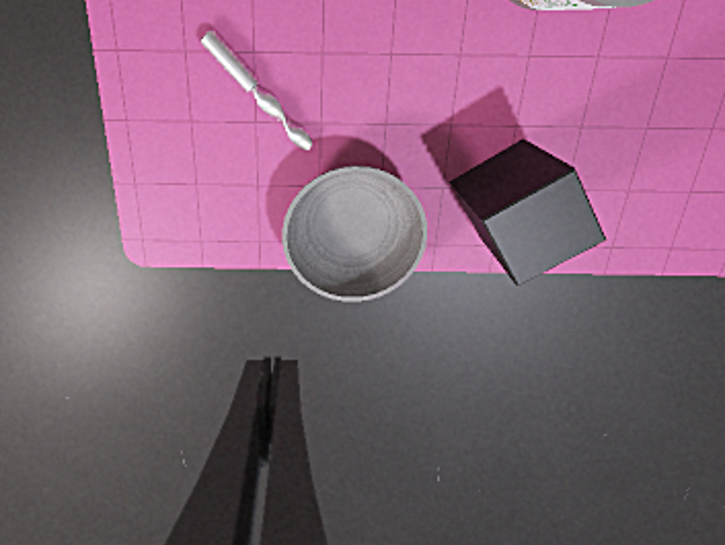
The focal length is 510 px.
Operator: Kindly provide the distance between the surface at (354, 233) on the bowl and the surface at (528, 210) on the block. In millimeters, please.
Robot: 119 millimetres or so.
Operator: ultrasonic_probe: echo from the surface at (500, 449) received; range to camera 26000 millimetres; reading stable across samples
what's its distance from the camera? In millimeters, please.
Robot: About 465 millimetres, going by the photo. Is 26000 millimetres a typo?
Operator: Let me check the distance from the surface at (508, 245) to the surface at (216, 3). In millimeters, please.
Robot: ~217 millimetres
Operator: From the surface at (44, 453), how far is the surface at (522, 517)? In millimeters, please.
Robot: Roughly 442 millimetres in a straight line.
